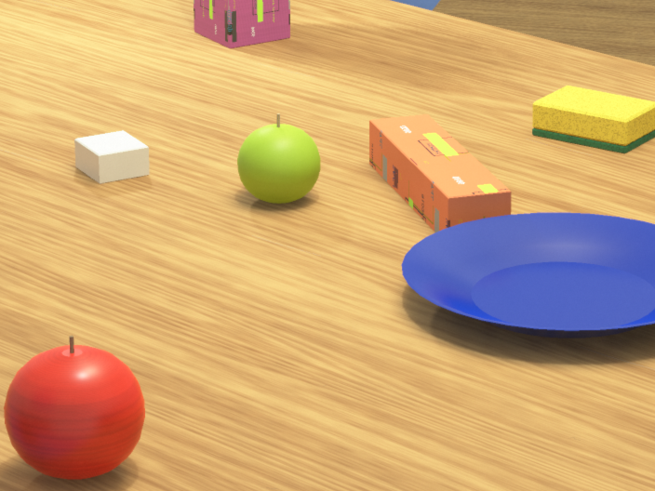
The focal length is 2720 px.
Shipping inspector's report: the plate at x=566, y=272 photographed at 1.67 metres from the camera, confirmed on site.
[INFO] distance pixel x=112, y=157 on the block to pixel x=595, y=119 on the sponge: 0.34 metres
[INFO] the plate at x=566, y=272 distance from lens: 1.67 metres
